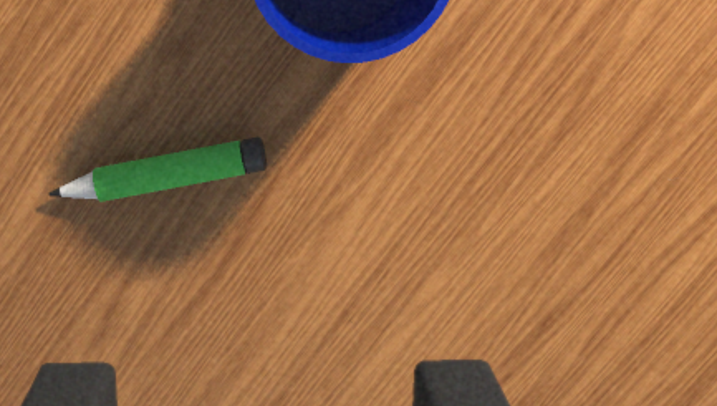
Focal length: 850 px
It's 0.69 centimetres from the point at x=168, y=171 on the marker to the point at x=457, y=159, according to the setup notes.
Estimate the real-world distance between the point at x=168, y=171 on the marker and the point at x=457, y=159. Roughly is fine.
About 12 centimetres, going by the photo. Is 0.69 centimetres a typo?
